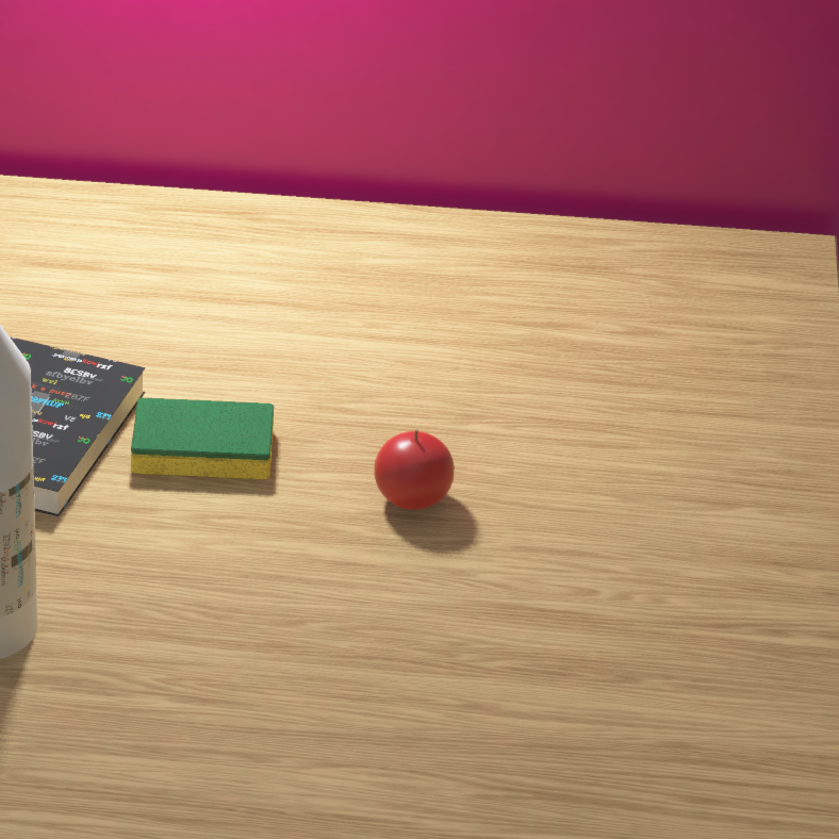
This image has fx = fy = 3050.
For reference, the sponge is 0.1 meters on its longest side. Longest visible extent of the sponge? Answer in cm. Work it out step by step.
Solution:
Actual size: about 10.0 cm (given)
There's nothing to calculate: the length is 10.0 cm.
